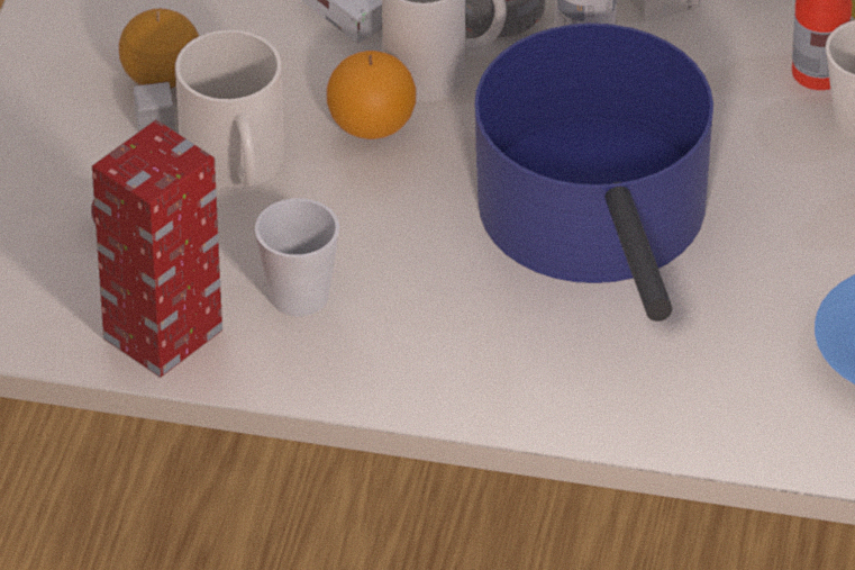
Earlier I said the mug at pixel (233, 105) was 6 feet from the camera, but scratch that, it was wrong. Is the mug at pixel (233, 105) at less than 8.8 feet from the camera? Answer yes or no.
No.

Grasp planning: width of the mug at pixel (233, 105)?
0.3 feet.

